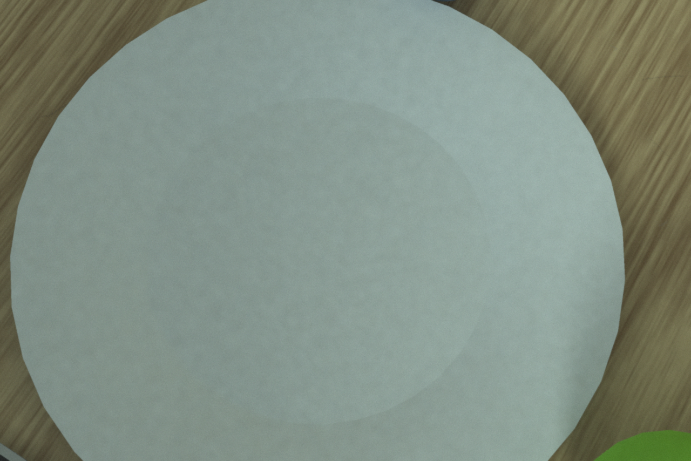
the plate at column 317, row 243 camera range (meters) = 0.477
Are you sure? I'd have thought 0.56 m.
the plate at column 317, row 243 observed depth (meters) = 0.477
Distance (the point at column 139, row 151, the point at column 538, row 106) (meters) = 0.179
